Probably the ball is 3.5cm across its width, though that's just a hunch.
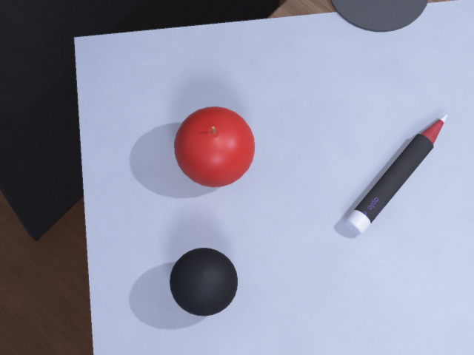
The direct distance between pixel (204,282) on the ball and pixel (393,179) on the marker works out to 19.6cm.
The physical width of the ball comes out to 5.5cm.
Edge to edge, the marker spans 1.9cm.
